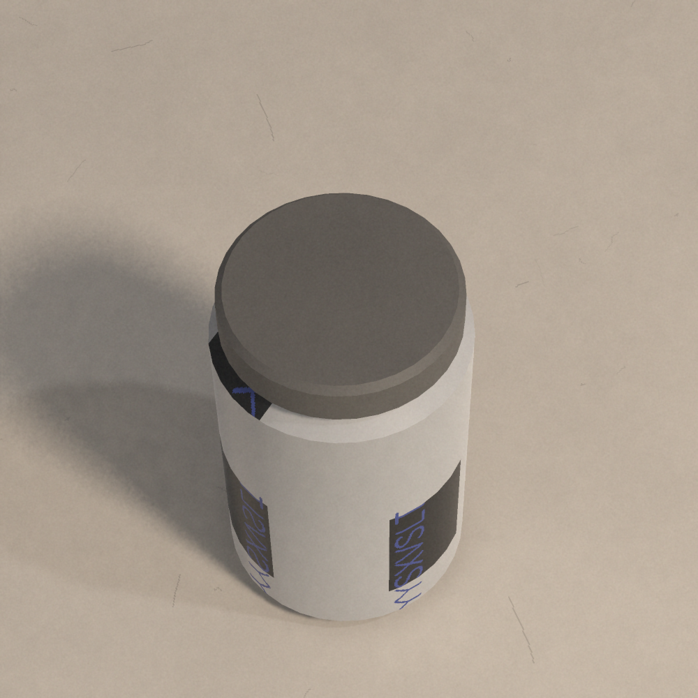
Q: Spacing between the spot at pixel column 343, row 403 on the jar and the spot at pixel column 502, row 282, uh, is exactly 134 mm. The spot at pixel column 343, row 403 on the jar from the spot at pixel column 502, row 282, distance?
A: 134 mm
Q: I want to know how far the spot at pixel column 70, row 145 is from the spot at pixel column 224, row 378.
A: 157 mm
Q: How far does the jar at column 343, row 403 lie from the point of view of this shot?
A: 373 mm.
